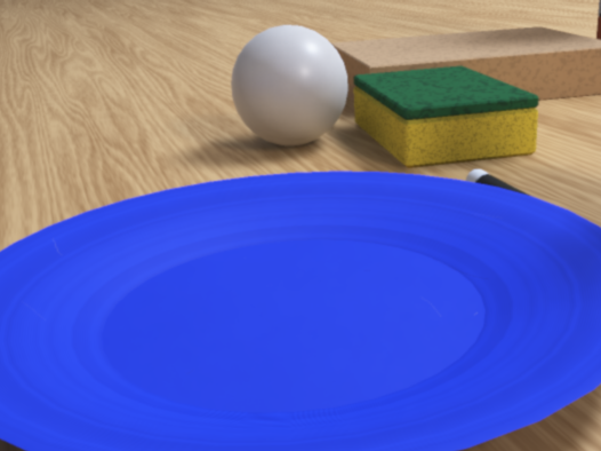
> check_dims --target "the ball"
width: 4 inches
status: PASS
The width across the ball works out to 4 inches.
